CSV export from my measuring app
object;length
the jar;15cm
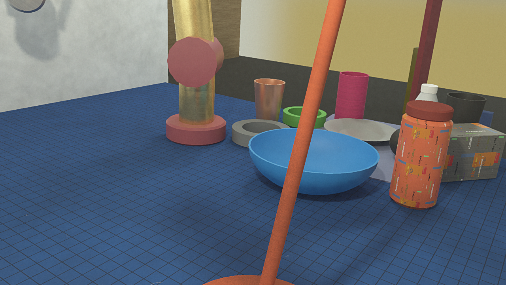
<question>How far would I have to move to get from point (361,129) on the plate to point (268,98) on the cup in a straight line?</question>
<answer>Straight line: 21cm.</answer>
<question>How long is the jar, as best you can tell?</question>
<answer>It's 15cm, as stated.</answer>
